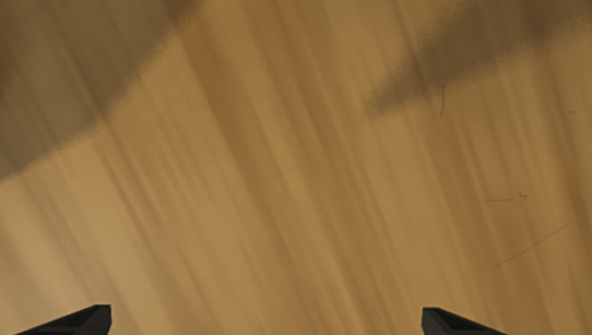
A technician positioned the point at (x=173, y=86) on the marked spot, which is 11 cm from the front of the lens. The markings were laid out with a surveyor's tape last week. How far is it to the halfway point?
5.5 cm
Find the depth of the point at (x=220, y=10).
10.8 cm
